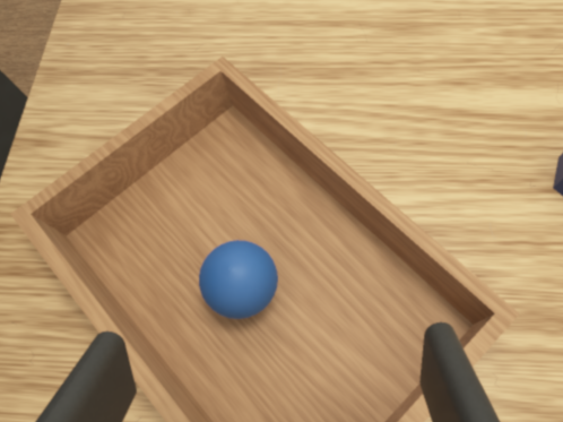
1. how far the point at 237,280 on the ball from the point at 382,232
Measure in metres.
0.083 m
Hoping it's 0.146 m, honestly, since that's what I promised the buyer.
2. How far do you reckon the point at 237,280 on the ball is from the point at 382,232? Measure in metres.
0.083 m
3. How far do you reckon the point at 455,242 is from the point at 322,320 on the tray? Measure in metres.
0.088 m
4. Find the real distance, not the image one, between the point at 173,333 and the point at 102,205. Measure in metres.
0.091 m
